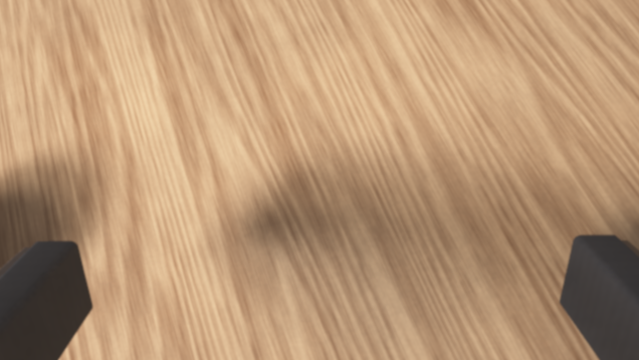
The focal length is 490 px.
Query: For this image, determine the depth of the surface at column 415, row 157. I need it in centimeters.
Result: around 11.8 cm
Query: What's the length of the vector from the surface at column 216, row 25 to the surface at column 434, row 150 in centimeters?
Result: around 7.4 cm
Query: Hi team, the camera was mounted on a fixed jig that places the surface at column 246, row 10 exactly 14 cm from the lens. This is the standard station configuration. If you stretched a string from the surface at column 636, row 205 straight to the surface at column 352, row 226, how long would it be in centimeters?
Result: around 6 cm
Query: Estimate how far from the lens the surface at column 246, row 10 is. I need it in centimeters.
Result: 14 cm
